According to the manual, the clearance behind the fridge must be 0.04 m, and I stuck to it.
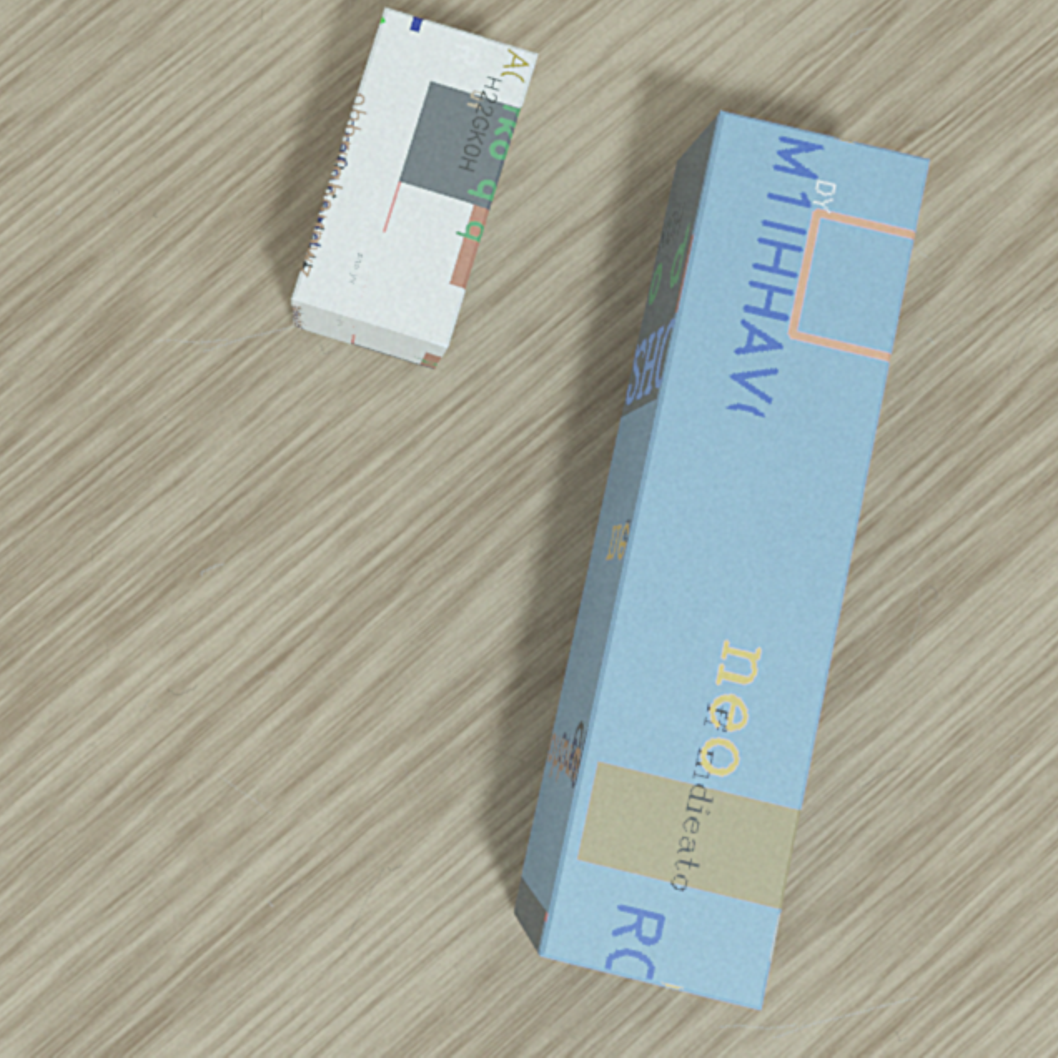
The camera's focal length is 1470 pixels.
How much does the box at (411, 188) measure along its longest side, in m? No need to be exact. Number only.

0.07

